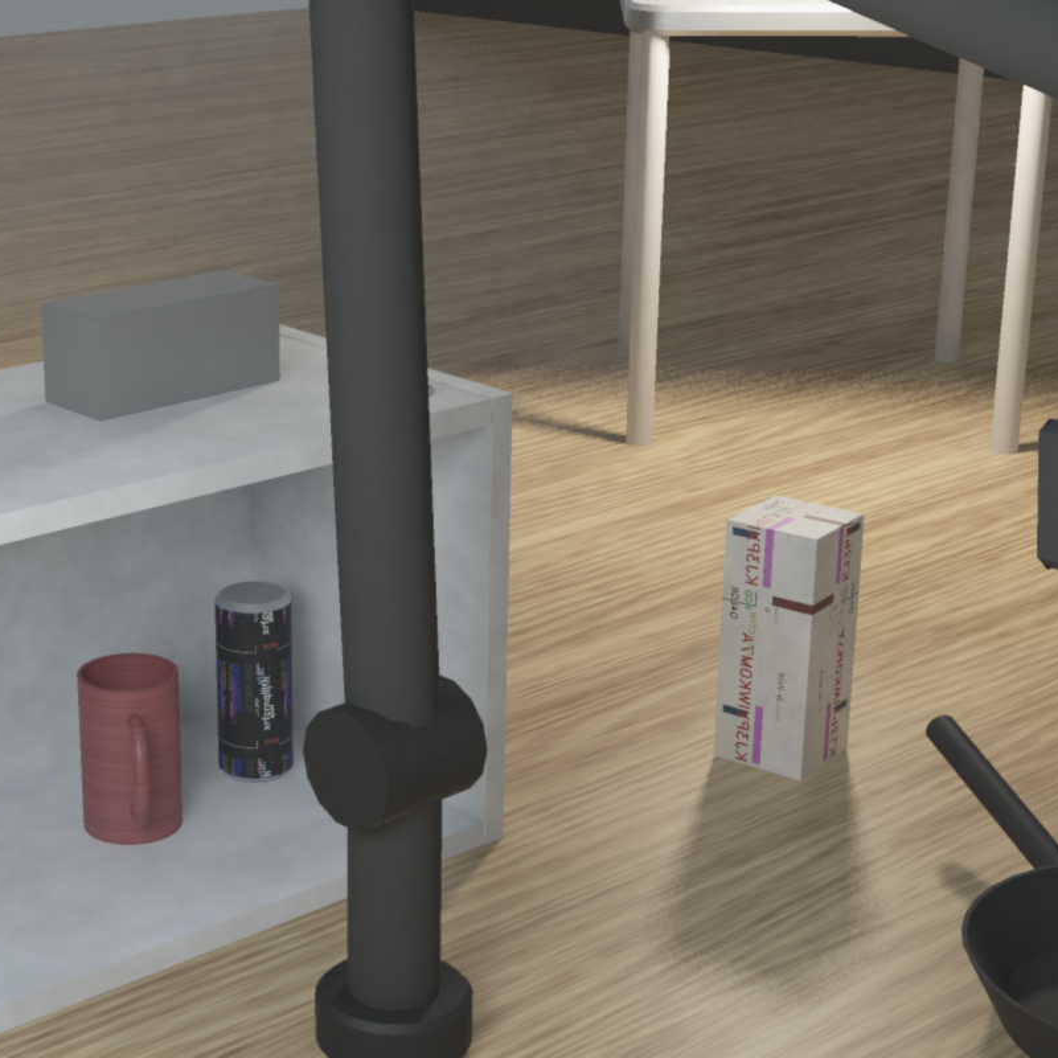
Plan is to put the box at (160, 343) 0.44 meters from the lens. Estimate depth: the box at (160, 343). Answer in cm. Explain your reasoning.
Actual span ≈ 15.6 cm
Endpoints: (44, 366), (278, 323)
Apparent span = √((278 - 44)² + (366 - 323)²) = 238 px
Focal length ≈ 2260 px
Depth = focal length × actual span / apparent span = 2260 × 15.6 / 238 = 148.1 cm
